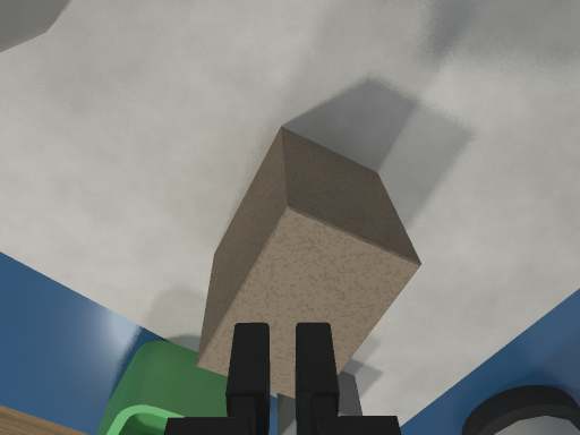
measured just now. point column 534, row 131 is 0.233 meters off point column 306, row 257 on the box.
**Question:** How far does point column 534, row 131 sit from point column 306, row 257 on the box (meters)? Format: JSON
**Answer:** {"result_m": 0.233}

